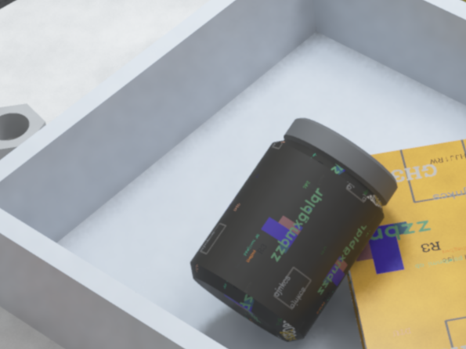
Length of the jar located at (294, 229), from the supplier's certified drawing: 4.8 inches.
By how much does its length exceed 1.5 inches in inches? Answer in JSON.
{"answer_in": 3.3}
